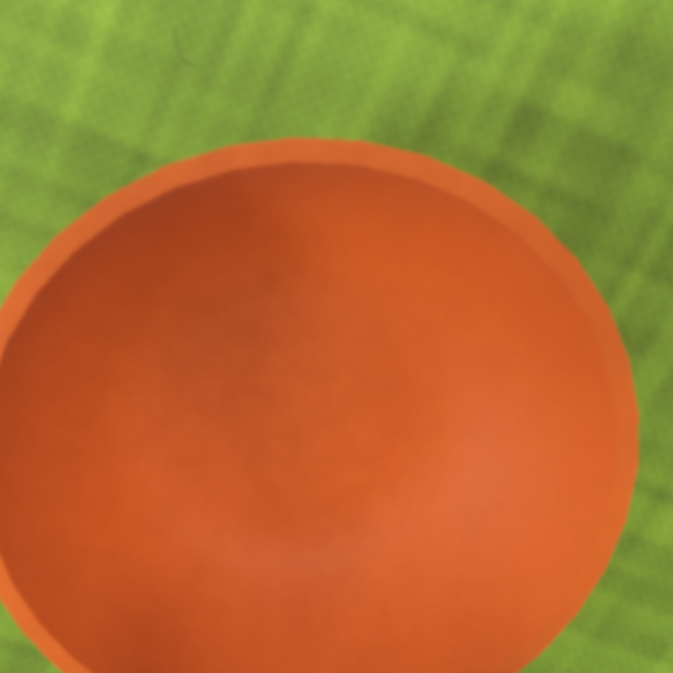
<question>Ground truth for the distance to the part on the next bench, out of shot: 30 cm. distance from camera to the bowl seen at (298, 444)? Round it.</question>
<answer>18 cm</answer>
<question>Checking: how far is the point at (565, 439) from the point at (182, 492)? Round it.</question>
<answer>6 cm</answer>
